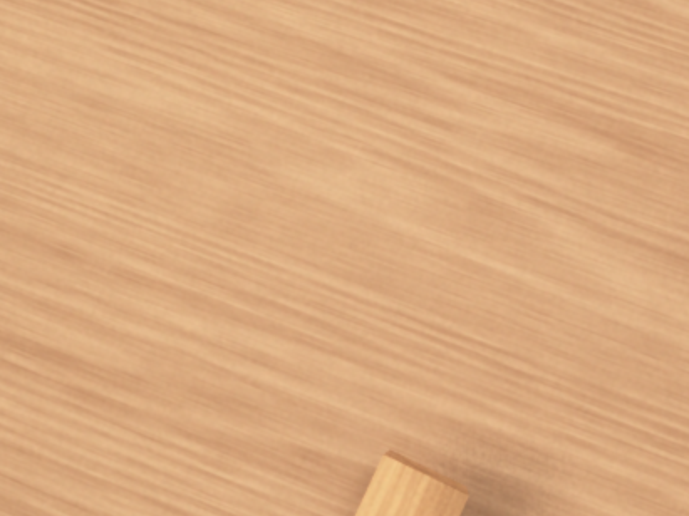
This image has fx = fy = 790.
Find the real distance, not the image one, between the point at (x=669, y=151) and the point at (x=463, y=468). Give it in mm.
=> roughly 179 mm
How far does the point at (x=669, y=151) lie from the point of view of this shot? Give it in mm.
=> roughly 371 mm
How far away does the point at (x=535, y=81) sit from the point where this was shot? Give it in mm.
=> roughly 386 mm
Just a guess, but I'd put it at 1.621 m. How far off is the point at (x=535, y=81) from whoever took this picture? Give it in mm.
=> roughly 386 mm
